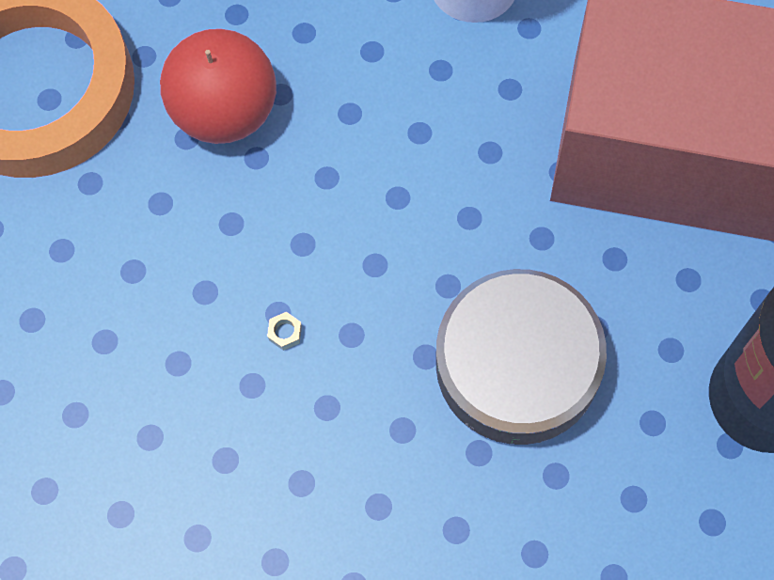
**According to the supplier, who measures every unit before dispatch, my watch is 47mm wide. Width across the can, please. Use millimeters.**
84mm.

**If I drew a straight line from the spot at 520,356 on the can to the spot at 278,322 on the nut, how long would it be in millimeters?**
130mm.

